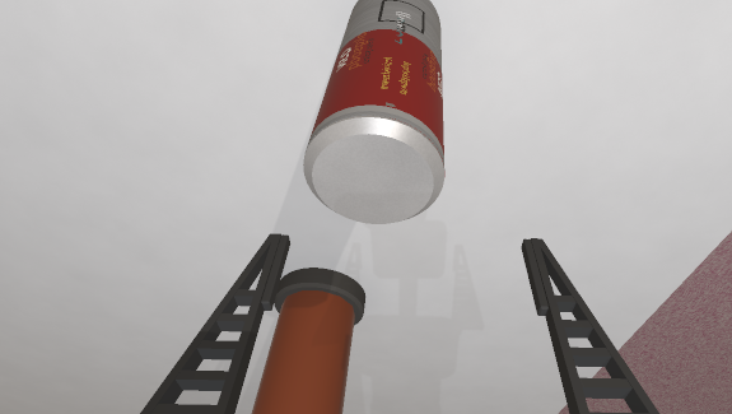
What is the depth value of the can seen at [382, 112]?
0.151 metres
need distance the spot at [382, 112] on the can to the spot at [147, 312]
0.479 metres
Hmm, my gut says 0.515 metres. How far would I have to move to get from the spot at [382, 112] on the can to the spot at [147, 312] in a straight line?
0.479 metres
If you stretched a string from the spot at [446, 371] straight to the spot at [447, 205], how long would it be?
0.302 metres
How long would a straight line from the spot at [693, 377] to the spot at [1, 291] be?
2.83 metres
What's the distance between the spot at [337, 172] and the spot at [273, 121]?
0.17 metres
